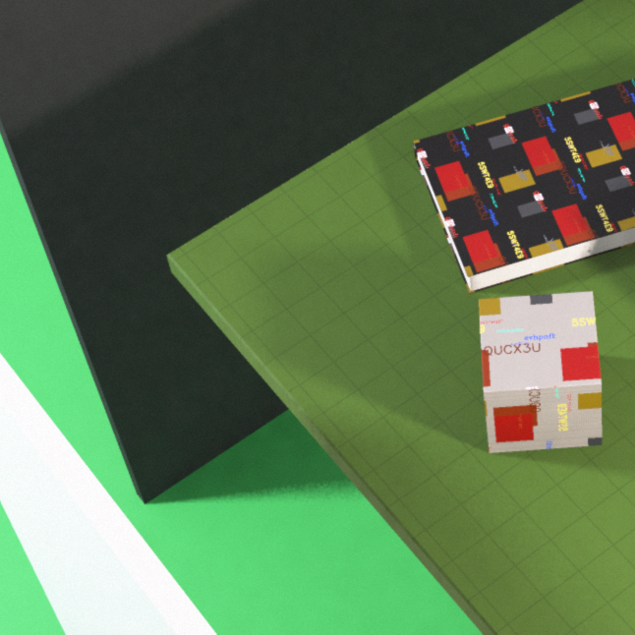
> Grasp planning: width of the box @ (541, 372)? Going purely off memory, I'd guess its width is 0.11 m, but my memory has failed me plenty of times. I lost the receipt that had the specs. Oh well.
Roughly 0.09 m
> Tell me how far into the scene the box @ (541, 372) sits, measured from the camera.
Roughly 1.57 m
